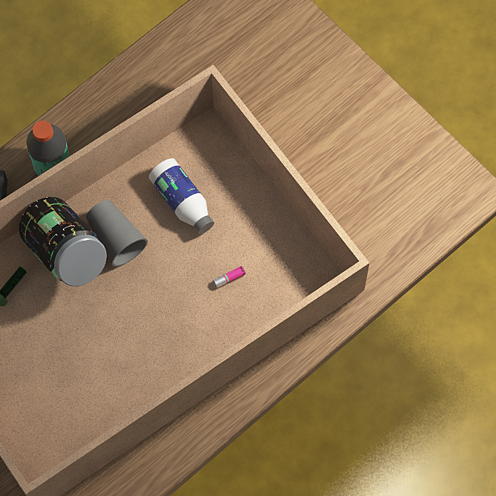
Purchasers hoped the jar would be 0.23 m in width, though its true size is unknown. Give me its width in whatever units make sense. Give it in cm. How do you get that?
Depth ≈ 244.5 cm
Edges: (41, 261), (84, 221)
Apparent size = √((84 - 41)² + (261 - 221)²) = 59 px
Focal length ≈ 1630 px
Physical size = depth × apparent size / focal length = 244.5 × 59 / 1630 = 8.8 cm
